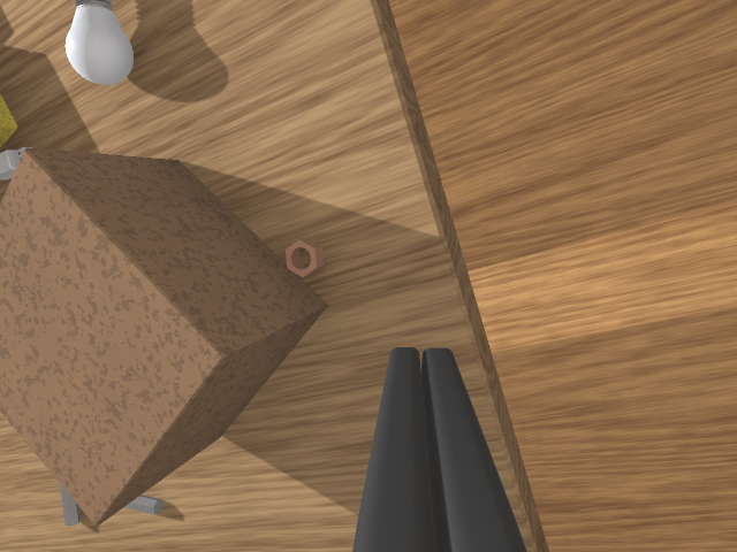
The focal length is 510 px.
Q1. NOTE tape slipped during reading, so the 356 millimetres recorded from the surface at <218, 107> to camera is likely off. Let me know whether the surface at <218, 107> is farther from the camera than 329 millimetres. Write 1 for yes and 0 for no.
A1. 0

